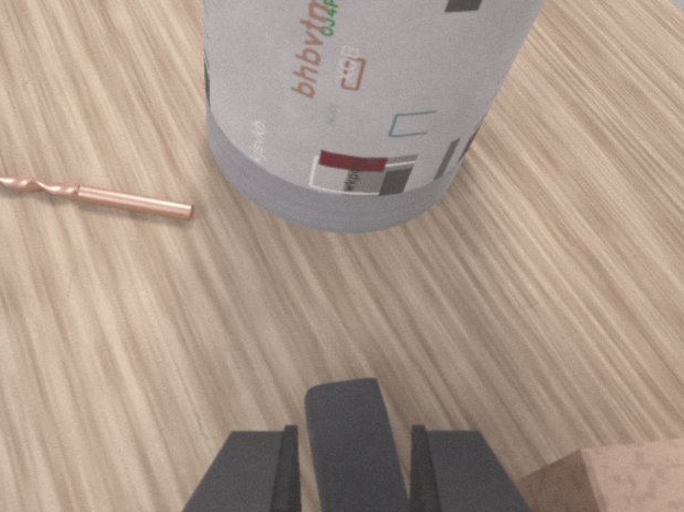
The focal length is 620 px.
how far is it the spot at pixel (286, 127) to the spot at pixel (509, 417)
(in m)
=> 0.076
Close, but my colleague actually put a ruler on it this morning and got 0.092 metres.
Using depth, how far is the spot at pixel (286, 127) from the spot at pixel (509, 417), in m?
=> 0.092
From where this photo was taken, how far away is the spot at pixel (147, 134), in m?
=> 0.186
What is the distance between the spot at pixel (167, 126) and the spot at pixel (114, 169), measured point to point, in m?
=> 0.022
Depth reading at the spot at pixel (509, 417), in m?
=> 0.159
